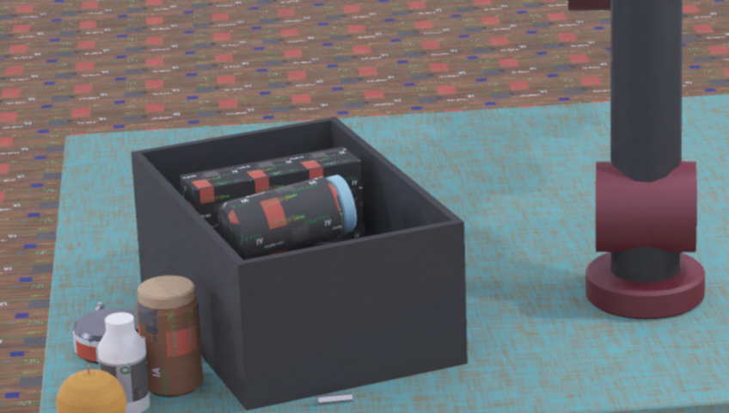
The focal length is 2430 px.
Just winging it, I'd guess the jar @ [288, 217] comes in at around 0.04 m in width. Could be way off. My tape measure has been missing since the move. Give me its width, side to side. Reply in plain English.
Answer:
For the jar @ [288, 217], the width is 0.07 m.
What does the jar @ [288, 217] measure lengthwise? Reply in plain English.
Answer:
The span of the jar @ [288, 217] along its longest direction is 0.15 m.
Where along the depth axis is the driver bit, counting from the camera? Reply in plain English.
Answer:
The distance from the camera to the driver bit is 2.61 m.
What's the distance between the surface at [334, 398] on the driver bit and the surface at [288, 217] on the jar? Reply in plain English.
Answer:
Measured in 3D, the distance from the surface at [334, 398] on the driver bit to the surface at [288, 217] on the jar is 0.21 m.
